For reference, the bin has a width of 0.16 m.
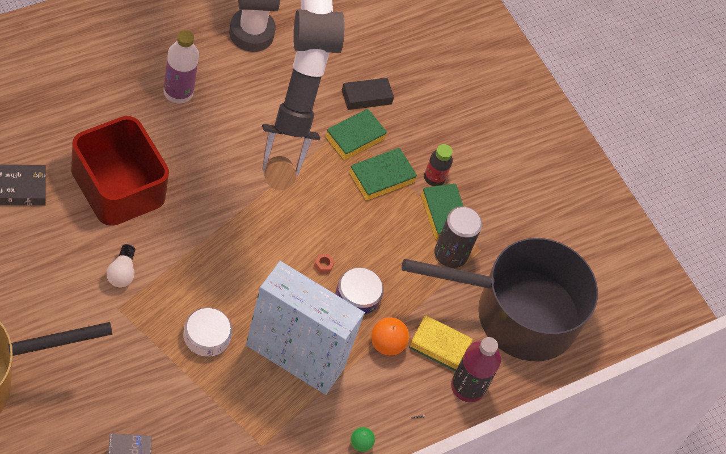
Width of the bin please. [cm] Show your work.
Physical size = 16.0 cm (given)
There's nothing to calculate: the width is 16.0 cm.
